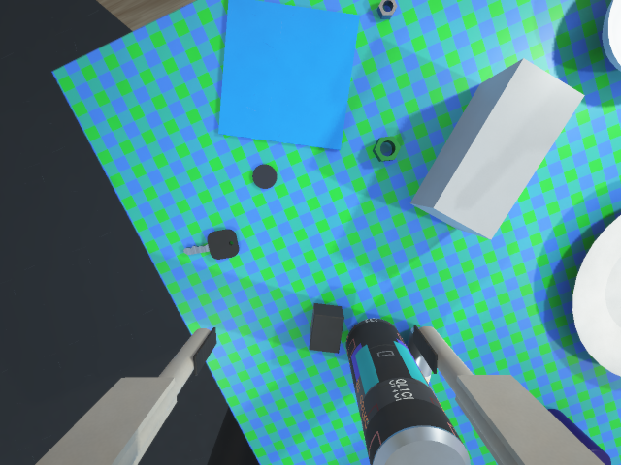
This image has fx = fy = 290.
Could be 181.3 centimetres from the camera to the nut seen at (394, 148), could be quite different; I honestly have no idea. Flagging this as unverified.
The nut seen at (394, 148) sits 24.9 centimetres from the camera.
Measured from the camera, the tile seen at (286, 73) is 24.4 centimetres away.
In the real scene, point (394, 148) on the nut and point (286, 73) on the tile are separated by 11 centimetres, point to point.
